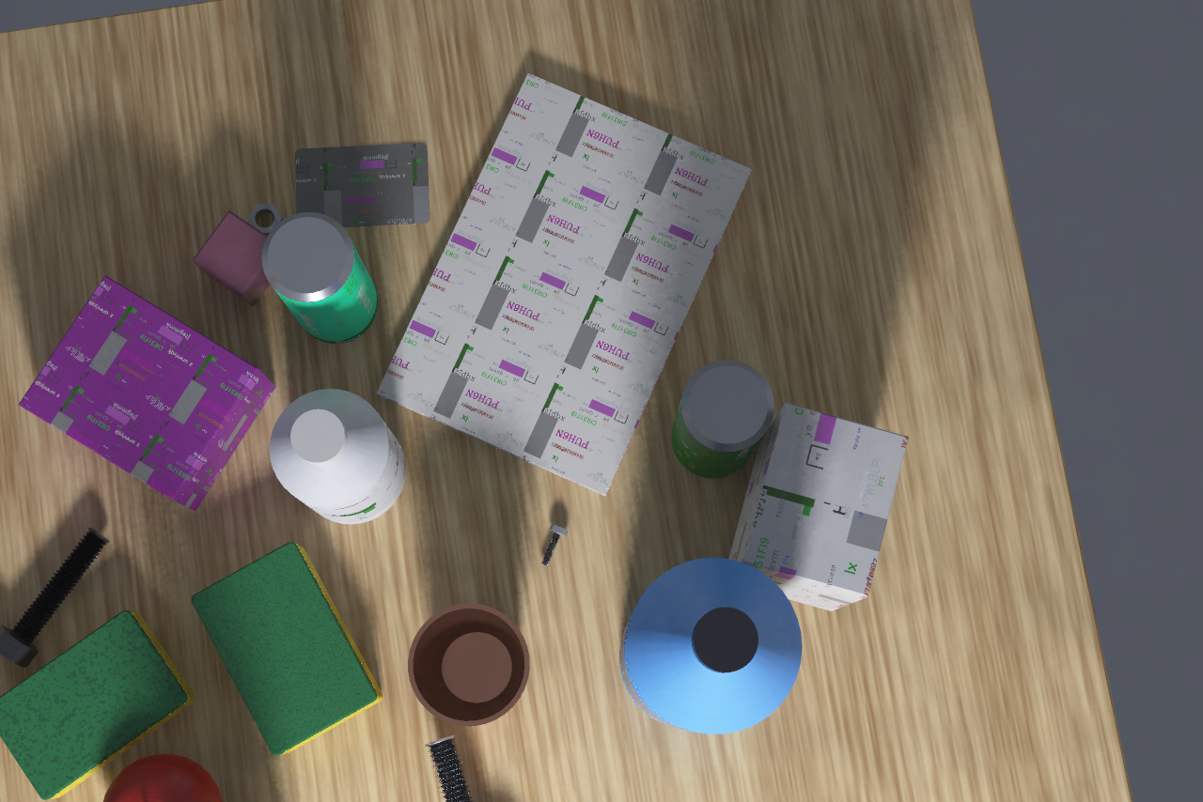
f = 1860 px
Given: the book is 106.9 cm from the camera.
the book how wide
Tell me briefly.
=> 14.2 cm
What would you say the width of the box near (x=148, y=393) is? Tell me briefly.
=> 11.1 cm wide.
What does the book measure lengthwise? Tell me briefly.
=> 20.8 cm end to end.
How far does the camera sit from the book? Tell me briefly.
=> Based on your figure, 106.9 cm.
